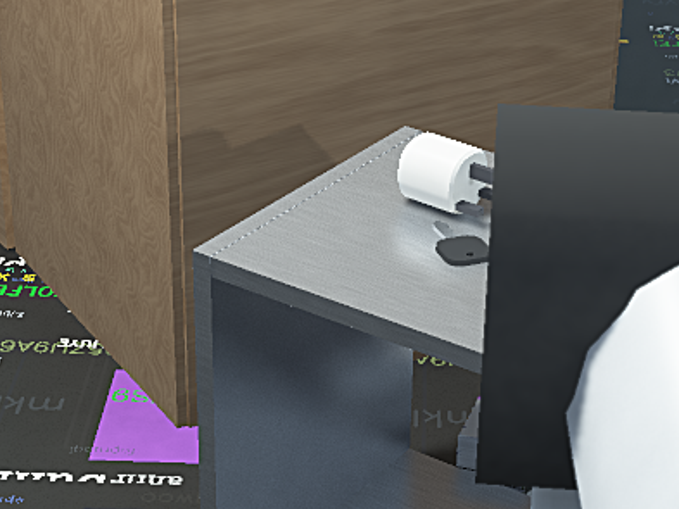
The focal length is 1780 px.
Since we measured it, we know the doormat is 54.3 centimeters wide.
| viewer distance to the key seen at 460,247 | 93.7 centimeters |
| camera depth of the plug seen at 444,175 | 96.2 centimeters |
